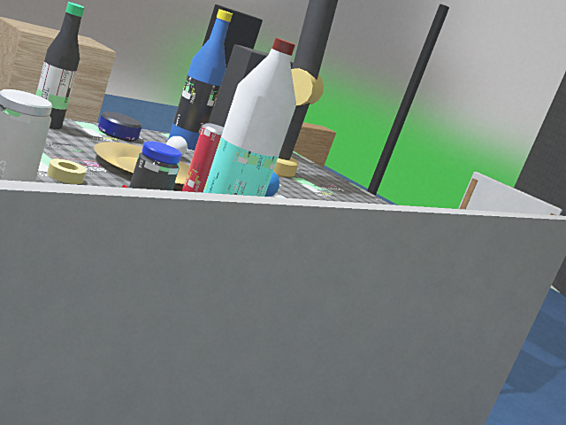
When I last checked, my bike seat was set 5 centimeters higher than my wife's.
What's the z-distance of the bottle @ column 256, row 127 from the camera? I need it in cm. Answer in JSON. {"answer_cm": 101}
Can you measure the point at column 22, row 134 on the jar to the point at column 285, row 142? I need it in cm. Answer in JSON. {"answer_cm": 76}
